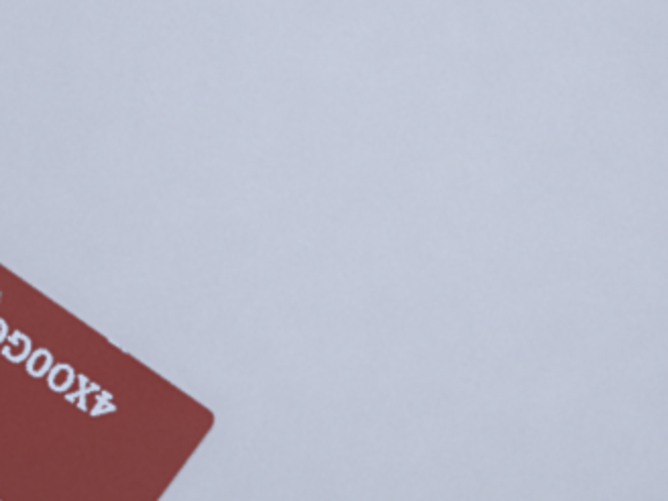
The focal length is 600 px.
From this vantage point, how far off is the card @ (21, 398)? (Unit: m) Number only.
0.154
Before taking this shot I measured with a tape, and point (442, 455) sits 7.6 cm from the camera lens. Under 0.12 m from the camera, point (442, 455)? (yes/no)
yes
